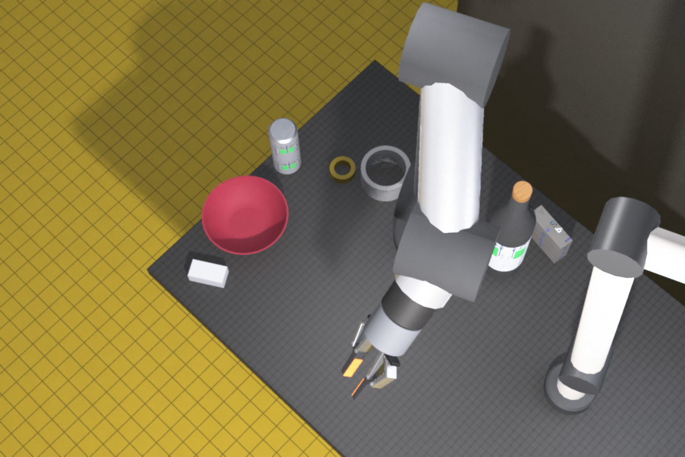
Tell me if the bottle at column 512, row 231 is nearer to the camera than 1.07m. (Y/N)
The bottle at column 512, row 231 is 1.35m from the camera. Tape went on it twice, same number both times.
N.

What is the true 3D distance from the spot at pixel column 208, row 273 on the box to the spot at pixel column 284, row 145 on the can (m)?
0.2m

